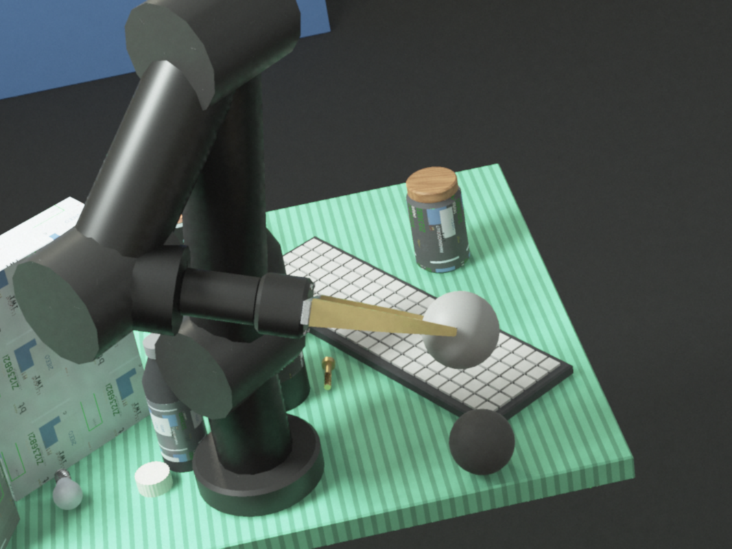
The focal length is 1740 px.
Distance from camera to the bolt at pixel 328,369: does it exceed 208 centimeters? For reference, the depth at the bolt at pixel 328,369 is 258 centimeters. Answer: yes
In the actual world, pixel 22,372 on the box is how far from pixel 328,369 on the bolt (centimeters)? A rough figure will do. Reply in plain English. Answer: Going straight from pixel 22,372 on the box to pixel 328,369 on the bolt covers 46 centimeters.
